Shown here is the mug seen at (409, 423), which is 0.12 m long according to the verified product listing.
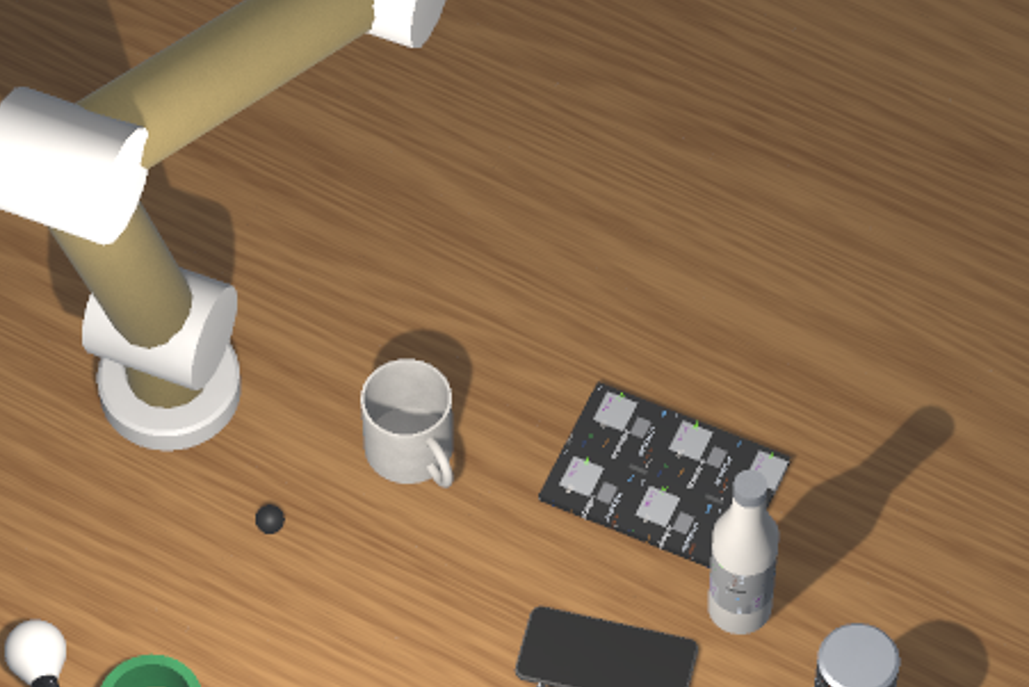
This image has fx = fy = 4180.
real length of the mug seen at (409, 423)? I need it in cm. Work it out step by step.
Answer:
Actual span = 12.0 cm (your figure)
No estimate is needed, so the answer is 12.0 cm.
